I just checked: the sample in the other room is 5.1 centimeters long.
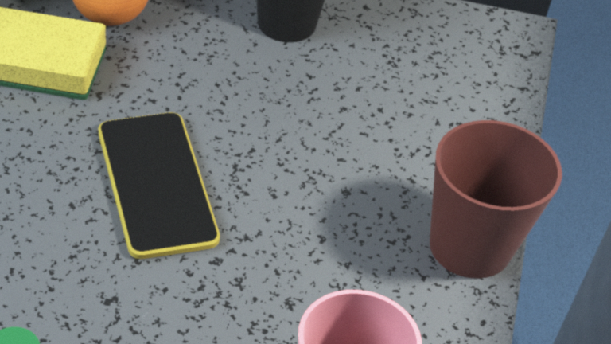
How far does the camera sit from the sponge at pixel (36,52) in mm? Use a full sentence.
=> Along the camera's viewing axis, the sponge at pixel (36,52) is 1033 mm out.
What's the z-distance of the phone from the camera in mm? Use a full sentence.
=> The depth of the phone is 968 mm.
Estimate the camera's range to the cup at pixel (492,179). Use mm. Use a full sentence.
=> In camera coordinates, the cup at pixel (492,179) has a depth of 931 mm.
